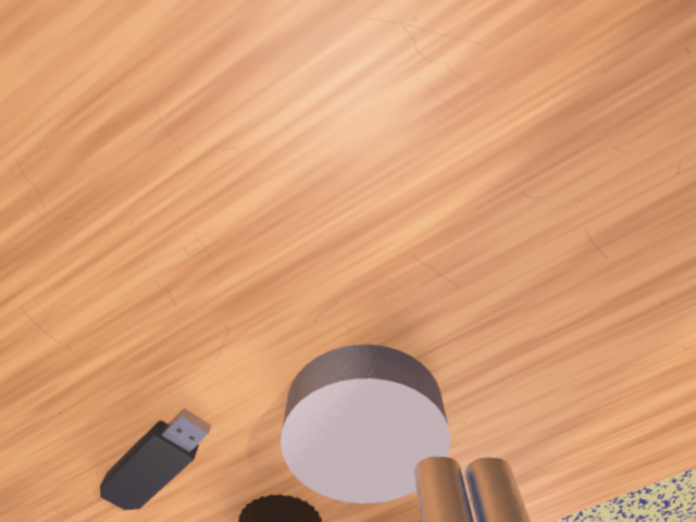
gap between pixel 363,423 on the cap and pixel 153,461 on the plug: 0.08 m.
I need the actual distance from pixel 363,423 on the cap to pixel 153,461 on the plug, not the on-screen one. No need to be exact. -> I get 0.08 m.
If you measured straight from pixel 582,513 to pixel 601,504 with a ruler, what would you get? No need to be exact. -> It comes to 0.01 m.
